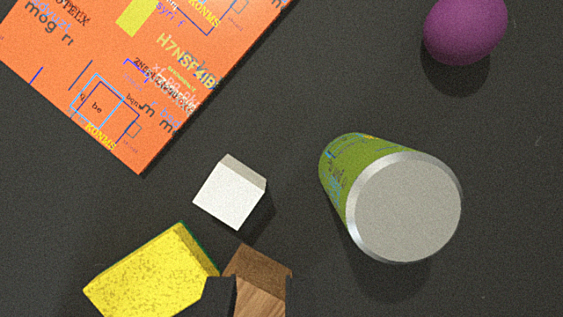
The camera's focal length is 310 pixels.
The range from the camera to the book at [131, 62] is 258 mm.
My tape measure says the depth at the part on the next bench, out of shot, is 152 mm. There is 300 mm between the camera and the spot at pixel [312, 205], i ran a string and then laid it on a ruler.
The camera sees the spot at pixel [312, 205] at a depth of 300 mm.
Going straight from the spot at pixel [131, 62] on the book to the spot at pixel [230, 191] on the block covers 143 mm.
